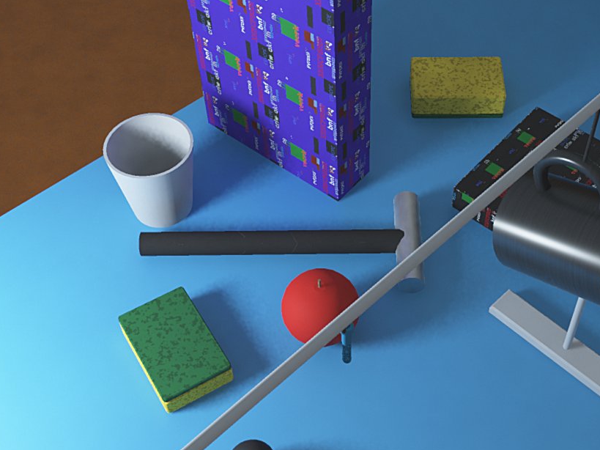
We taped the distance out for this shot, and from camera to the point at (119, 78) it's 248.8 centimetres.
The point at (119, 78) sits 248.8 centimetres from the camera.
